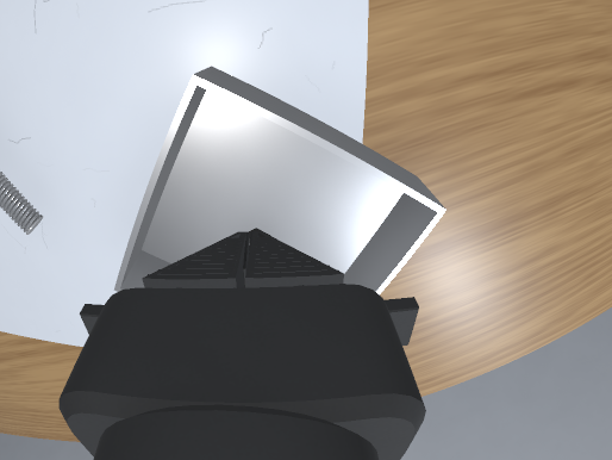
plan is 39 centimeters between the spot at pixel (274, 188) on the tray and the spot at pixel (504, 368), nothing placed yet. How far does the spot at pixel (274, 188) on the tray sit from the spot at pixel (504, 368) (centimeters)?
48.7
